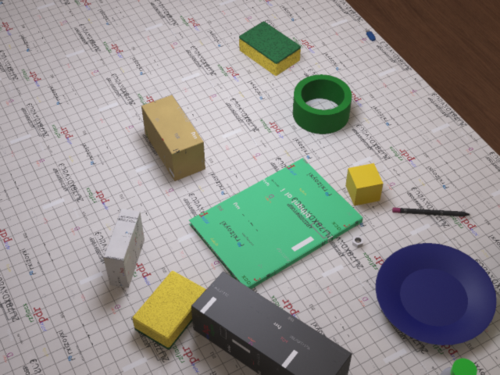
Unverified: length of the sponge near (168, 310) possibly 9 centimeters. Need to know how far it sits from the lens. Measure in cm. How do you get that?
Real size: about 10.2 cm
Edge pixels: (147, 337), (191, 281)
Apparent size = sqrt((191 - 147)^2 + (337 - 281)^2) = 71 px
Focal length: about 820 px
Depth = focal length * real size / apparent size = 820 * 10.2 / 71 = 117.8 cm
